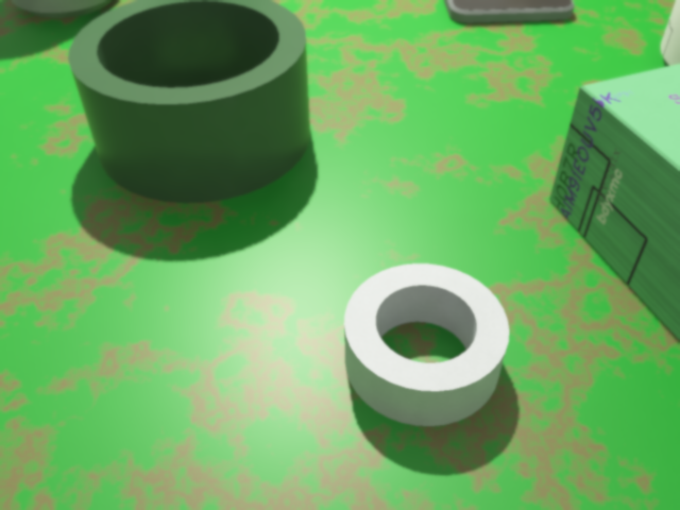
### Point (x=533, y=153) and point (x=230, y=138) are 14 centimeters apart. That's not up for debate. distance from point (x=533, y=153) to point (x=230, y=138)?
14 centimeters

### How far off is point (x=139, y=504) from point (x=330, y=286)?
10.1 centimeters

